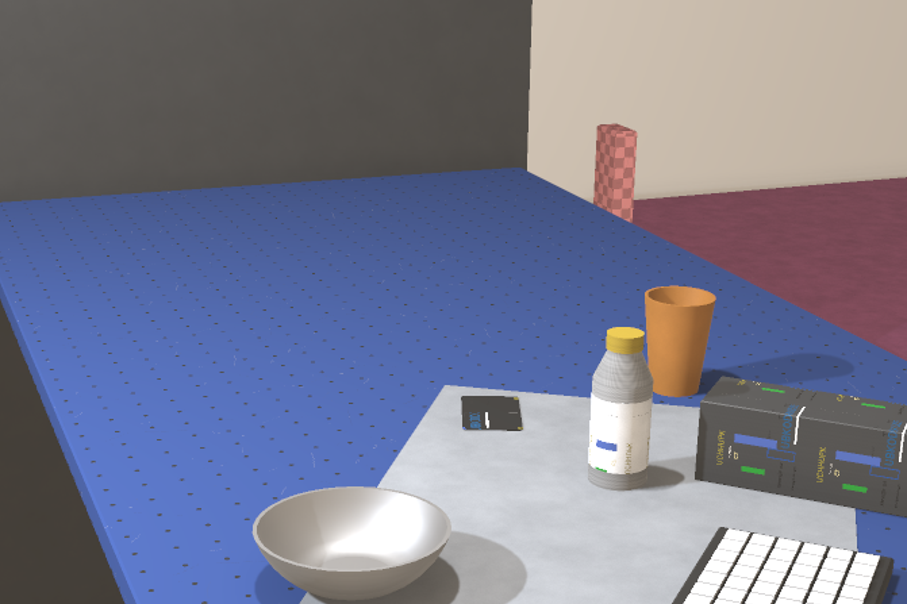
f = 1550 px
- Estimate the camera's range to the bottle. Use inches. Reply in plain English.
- 48.7 inches from the camera.
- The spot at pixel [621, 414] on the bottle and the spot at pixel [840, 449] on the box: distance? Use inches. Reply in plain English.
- Roughly 6.9 inches in a straight line.
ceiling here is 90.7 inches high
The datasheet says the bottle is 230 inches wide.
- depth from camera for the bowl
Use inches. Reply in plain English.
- Its depth is about 45.1 inches.
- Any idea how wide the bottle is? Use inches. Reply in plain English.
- About 1.9 inches, going by the photo. Is 230 inches a typo?
